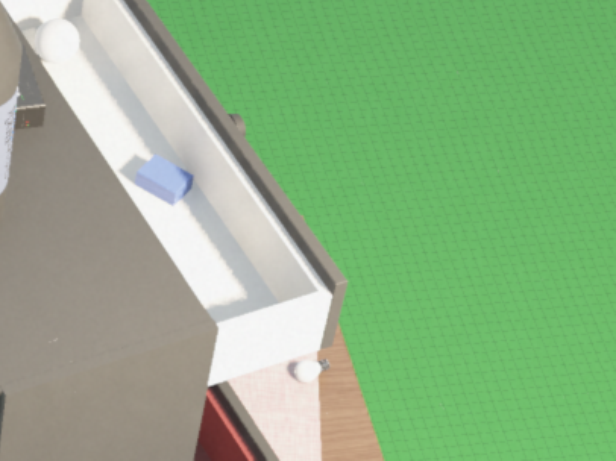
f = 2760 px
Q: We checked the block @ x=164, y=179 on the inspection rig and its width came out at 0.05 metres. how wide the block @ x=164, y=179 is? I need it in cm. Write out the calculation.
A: Actual size ≈ 5.0 cm (from the question)
No estimate is needed, so the answer is 5.0 cm.
